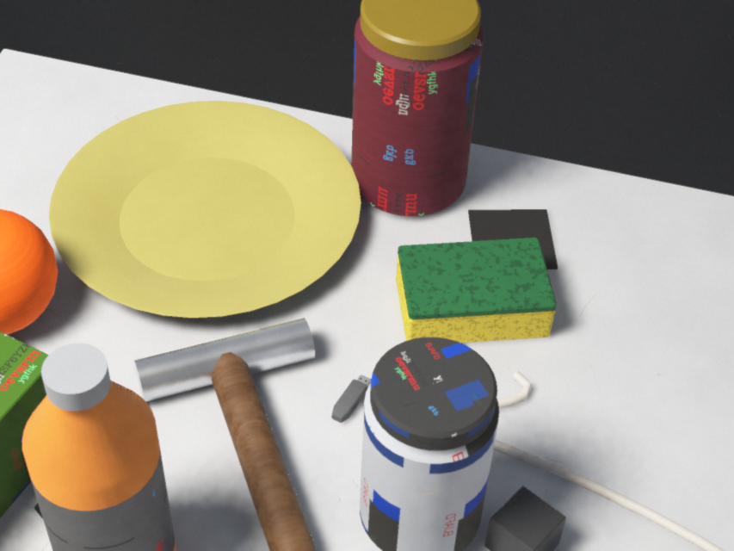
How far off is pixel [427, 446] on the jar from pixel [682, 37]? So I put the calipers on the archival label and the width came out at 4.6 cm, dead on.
194.4 cm
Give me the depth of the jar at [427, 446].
62.2 cm
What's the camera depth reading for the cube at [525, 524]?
69.2 cm
